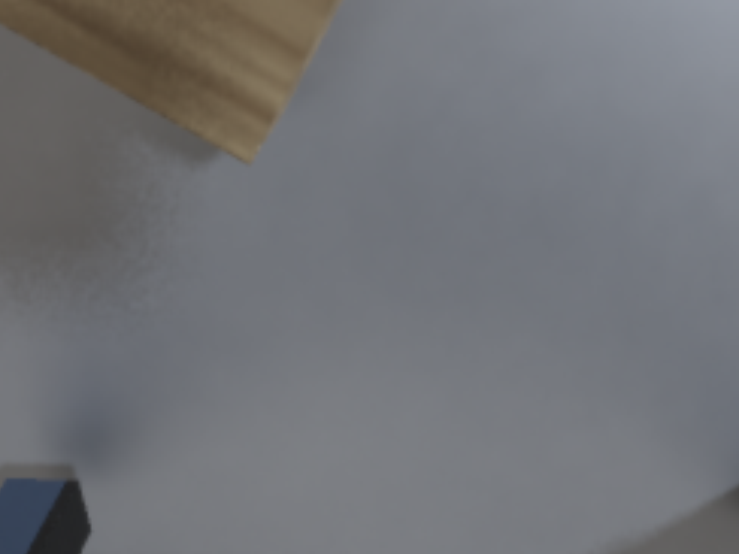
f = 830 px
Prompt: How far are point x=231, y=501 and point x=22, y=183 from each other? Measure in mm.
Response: 55

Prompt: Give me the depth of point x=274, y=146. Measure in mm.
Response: 102

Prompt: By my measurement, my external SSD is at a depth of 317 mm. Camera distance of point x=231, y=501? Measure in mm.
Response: 128

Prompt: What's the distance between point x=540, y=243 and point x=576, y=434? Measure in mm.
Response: 31

